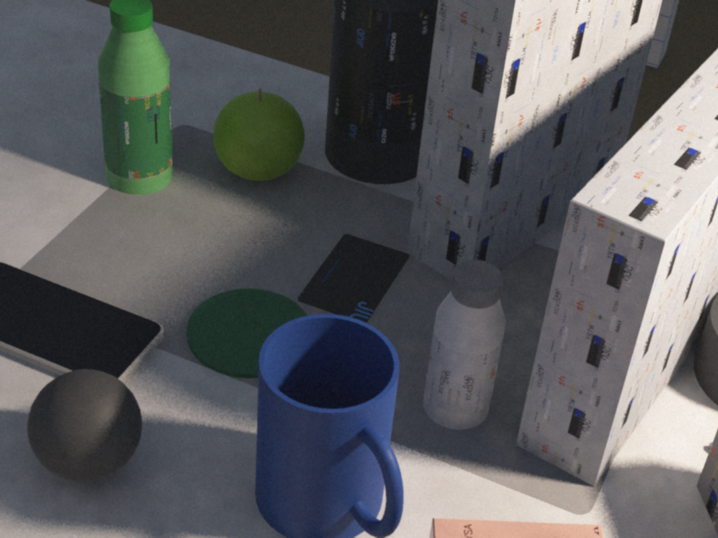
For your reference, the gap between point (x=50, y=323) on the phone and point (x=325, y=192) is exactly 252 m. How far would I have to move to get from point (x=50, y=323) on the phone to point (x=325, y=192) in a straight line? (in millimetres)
It looks closer to 252mm, so I'd double-check that 252 m.
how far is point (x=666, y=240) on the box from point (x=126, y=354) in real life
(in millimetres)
368mm.
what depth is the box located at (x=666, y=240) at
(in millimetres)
669mm.
